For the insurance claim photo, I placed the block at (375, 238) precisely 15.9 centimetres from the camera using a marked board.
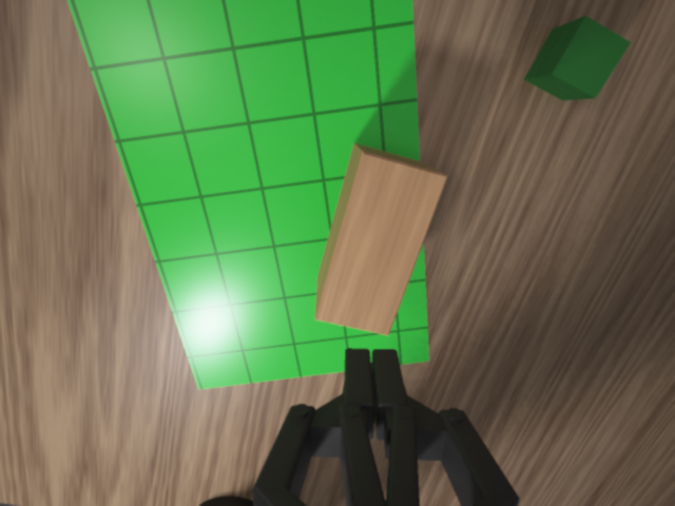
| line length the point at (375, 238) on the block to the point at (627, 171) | 16.1 centimetres. |
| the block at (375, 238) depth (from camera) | 15.9 centimetres. |
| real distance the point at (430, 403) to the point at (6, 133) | 30.8 centimetres. |
